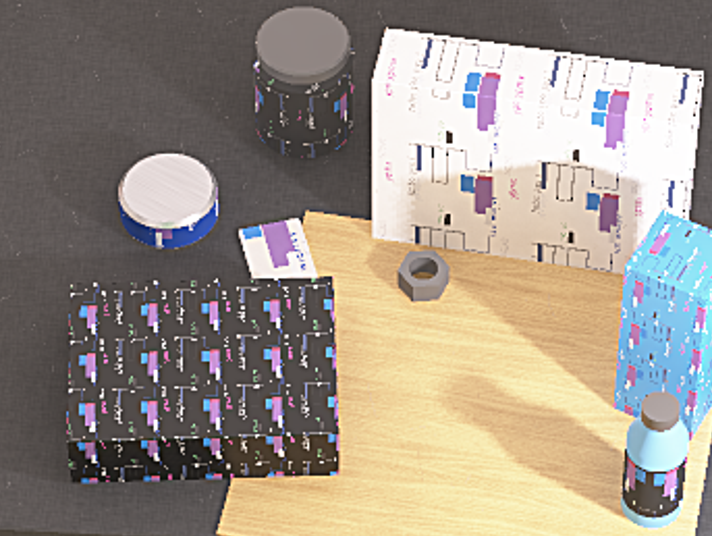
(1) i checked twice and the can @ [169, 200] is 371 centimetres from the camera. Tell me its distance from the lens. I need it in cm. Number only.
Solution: 371
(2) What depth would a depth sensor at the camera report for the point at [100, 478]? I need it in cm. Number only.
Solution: 353
